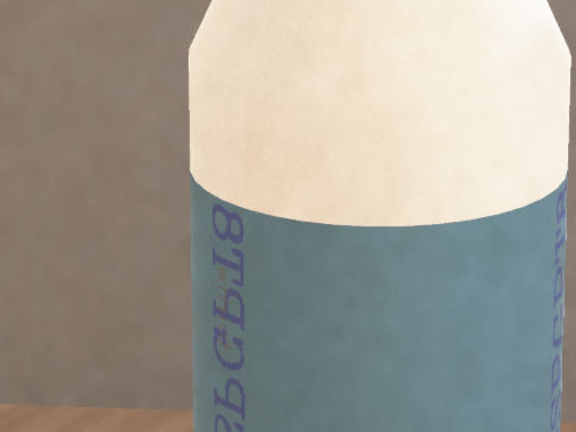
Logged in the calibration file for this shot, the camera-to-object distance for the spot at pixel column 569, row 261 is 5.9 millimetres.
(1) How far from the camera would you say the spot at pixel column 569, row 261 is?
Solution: That 5.9 millimetres doesn't fit this picture. I'd estimate 661 millimetres.
